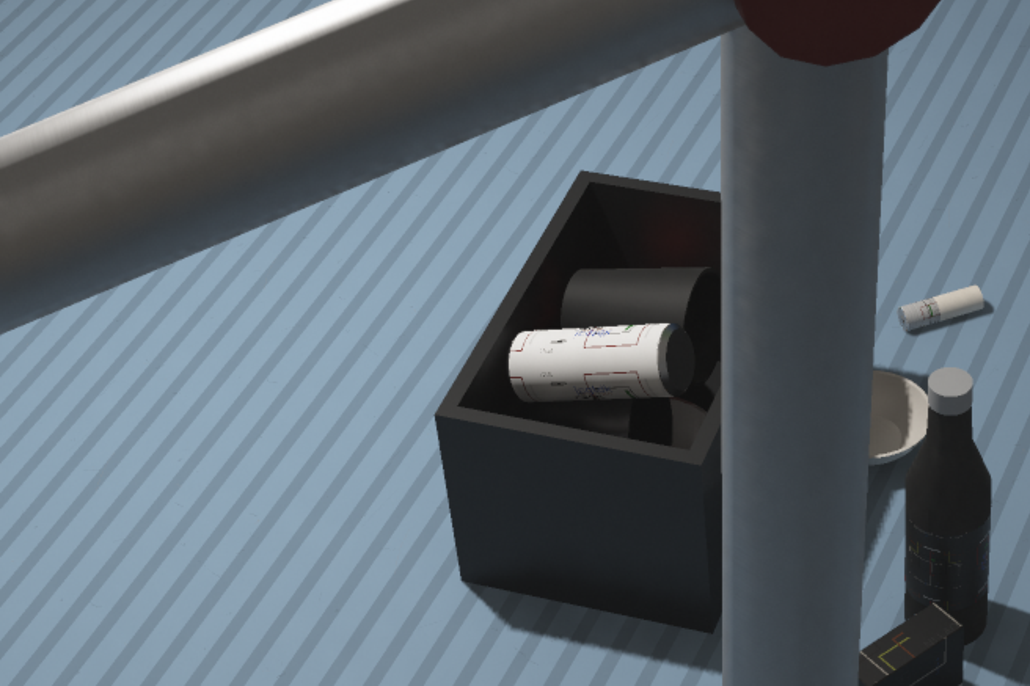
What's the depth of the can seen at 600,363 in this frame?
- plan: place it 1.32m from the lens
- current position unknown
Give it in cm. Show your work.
True size ≈ 14.1 cm
Edge pixels: (506, 367), (692, 359)
Size in the image = √((692 − 506)² + (367 − 359)²) = 186 px
Focal length ≈ 2440 px
Distance from the camera = focal length × true size ÷ size in the image = 2440 × 14.1 ÷ 186 = 185.0 cm
